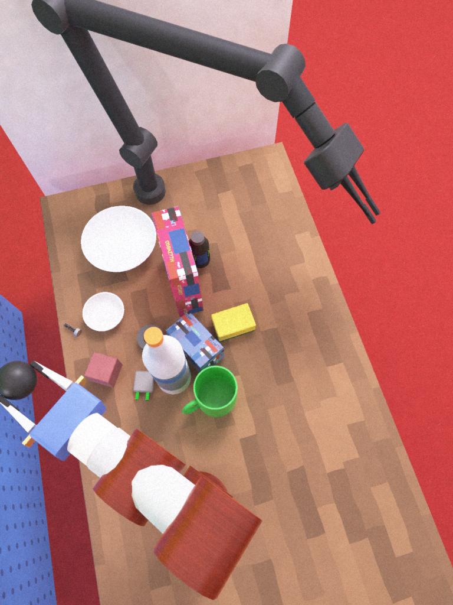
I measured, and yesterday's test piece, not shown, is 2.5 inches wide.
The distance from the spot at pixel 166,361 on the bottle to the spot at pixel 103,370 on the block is 8.9 inches.
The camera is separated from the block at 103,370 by 38.8 inches.
